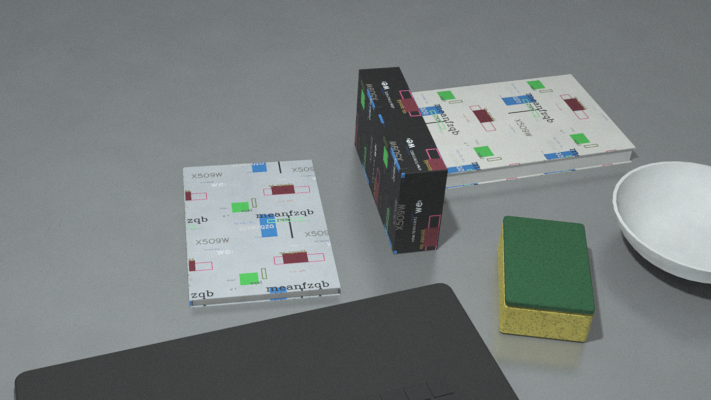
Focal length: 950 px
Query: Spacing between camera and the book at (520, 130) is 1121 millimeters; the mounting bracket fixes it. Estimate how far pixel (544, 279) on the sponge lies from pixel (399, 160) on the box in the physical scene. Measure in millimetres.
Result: 179
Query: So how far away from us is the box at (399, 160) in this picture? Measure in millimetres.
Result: 921
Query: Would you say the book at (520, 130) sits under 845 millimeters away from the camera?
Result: No
